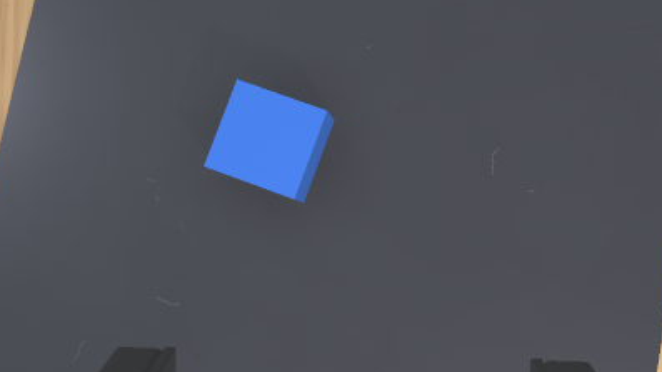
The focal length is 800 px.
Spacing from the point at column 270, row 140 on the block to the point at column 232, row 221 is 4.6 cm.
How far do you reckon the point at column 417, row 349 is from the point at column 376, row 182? 7.4 cm
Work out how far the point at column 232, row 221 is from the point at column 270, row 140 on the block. 4.6 cm, as you mentioned.
